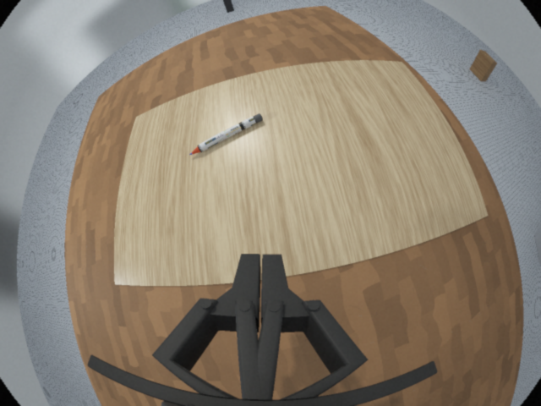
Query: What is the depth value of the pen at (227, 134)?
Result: 0.196 m
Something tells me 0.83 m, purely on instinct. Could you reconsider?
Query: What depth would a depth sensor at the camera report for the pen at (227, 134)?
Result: 0.196 m
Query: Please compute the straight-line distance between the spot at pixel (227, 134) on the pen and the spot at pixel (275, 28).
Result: 0.284 m
